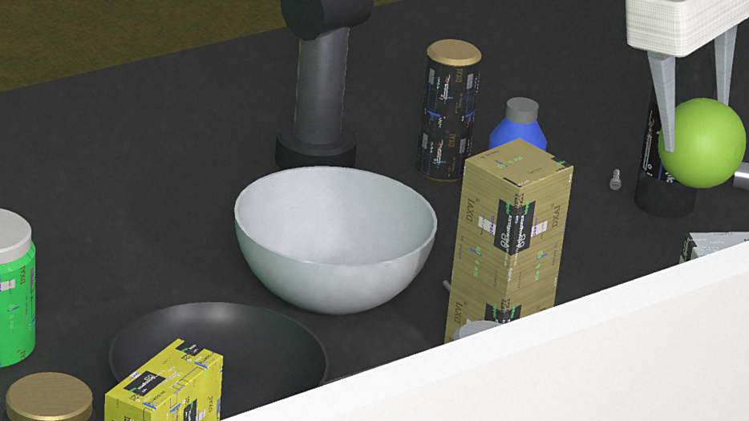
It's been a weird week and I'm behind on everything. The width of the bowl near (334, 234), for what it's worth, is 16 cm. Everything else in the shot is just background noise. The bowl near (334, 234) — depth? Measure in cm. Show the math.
Physical span ~ 16.0 cm (given)
Opposite edges: (238, 240), (433, 240)
Span in pixels = 433 - 238 = 195 px
Focal length ~ 2300 px
Depth = focal length * physical span / span in pixels = 2300 * 16.0 / 195 = 188.7 cm
